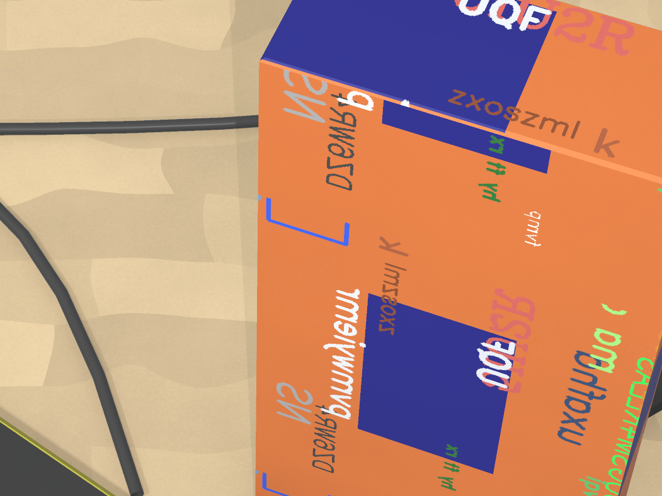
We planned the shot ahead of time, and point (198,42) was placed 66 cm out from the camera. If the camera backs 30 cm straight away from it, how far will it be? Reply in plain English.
That comes to 96 cm.
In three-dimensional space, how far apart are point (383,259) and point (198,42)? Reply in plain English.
Straight line: 22.6 cm.
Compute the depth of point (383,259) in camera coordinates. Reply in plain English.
The depth is 45 cm.
